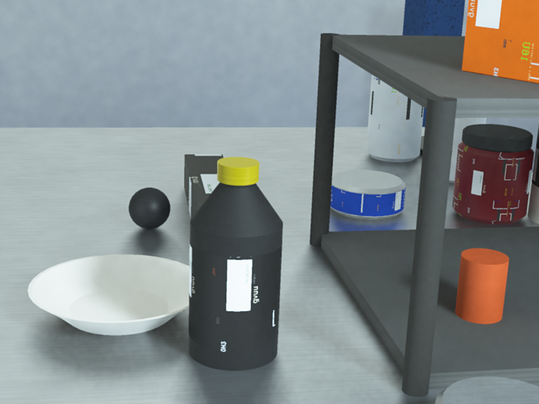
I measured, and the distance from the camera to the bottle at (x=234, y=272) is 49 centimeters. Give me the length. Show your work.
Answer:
Depth ≈ 49.0 cm, as given
Edge pixels: (234, 370), (237, 156)
Span in the image = √((237 − 234)² + (370 − 156)²) = 214 px
Focal length ≈ 950 px
Physical span = depth × span in the image / focal length = 49.0 × 214 / 950 = 11.0 cm
